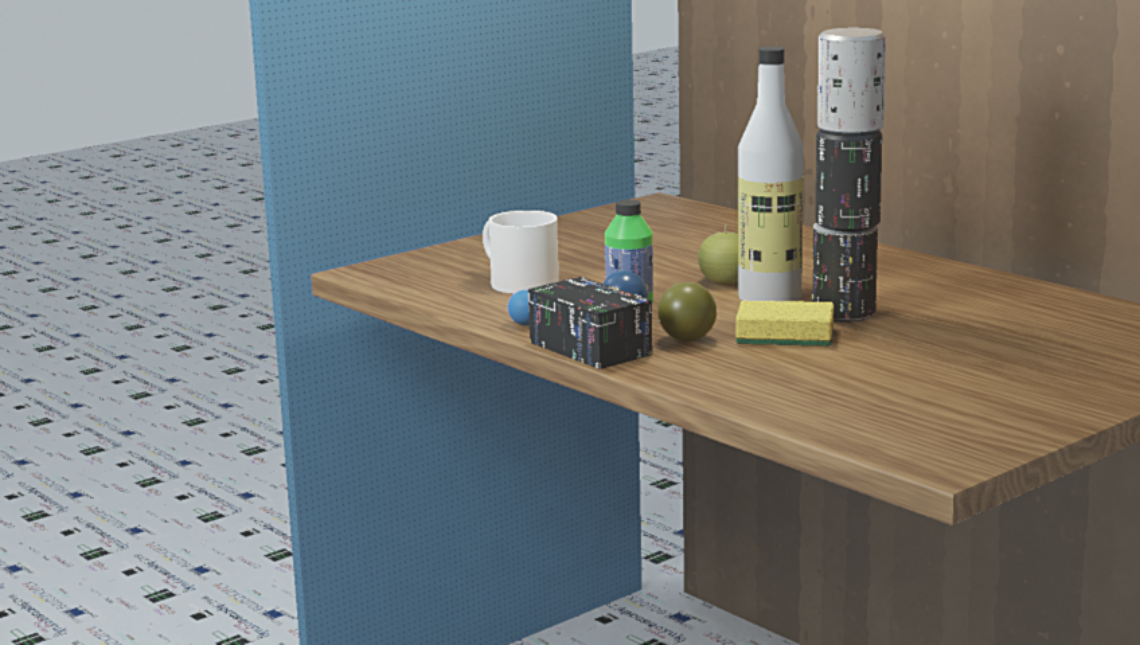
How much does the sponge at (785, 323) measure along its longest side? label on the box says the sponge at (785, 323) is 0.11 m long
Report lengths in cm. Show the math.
Physical size ≈ 11.0 cm, as given
So the length is 11.0 cm.
